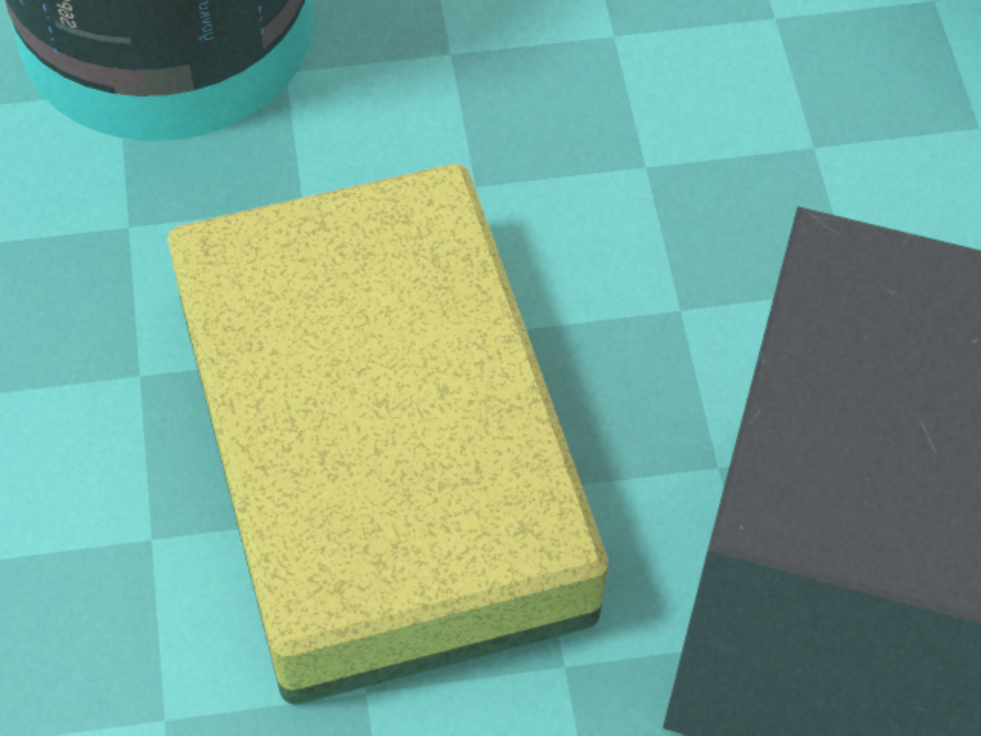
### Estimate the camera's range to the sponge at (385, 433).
0.358 meters

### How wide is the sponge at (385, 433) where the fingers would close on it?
0.06 meters

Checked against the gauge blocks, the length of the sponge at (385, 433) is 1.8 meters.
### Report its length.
1.8 meters can't be right. It looks like about 0.094 meters.

